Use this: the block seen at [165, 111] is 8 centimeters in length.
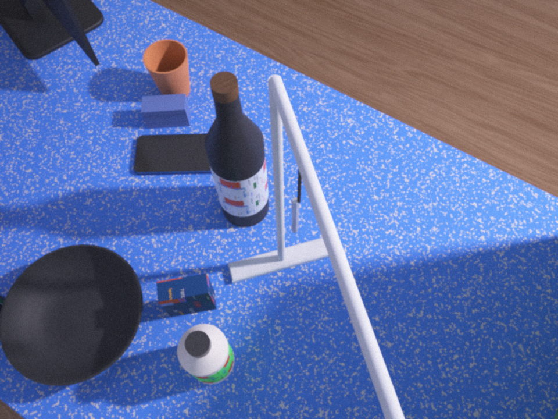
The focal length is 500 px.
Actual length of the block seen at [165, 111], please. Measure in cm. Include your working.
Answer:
Real span = 8.0 cm (given)
So the length is 8.0 cm.
